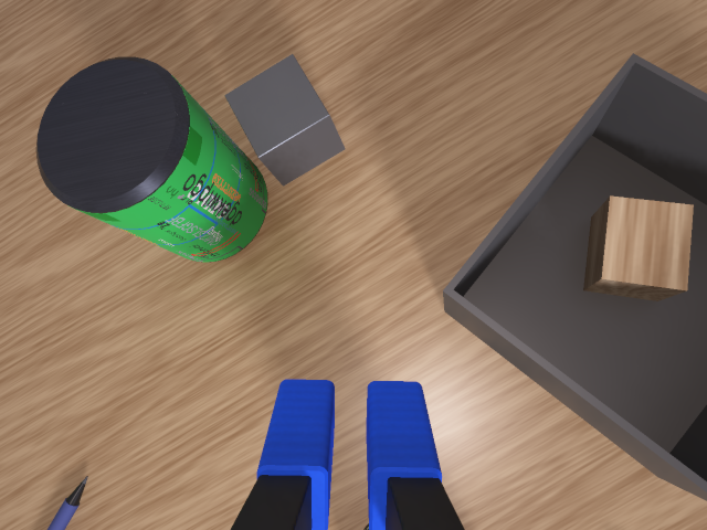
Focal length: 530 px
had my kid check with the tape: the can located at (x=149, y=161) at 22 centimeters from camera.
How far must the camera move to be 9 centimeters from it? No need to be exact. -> 13 centimeters
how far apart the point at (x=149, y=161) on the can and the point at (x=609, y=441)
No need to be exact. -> 26 centimeters
